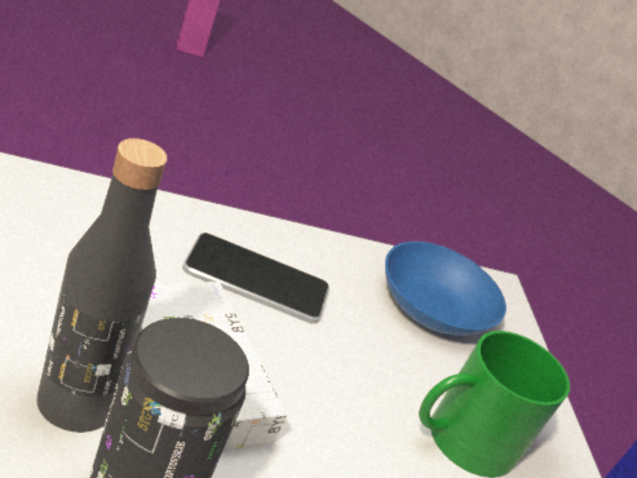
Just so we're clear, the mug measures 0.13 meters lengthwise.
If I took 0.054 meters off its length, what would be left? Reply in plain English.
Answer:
Going by the figure you gave, it's 0.076 meters.
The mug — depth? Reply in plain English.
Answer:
Depth: 0.74 meters.
